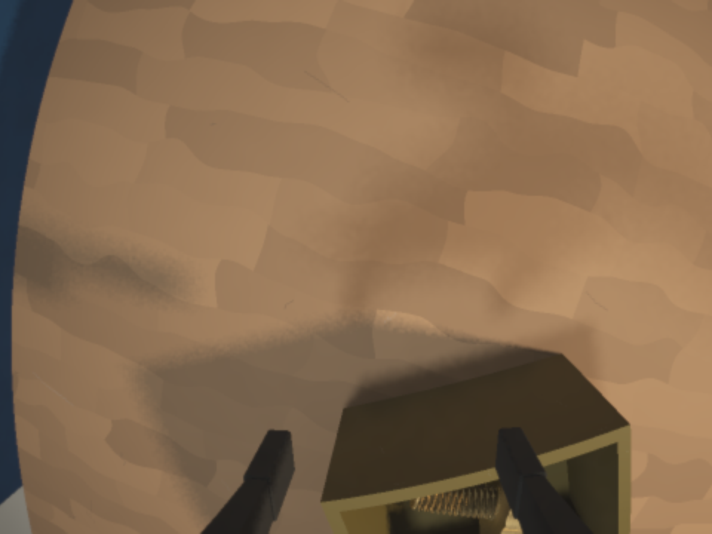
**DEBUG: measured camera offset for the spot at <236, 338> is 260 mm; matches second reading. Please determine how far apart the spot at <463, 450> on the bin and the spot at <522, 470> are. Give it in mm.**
75 mm

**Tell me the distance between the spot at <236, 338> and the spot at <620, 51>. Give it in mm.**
283 mm

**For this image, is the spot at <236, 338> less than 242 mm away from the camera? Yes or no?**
no

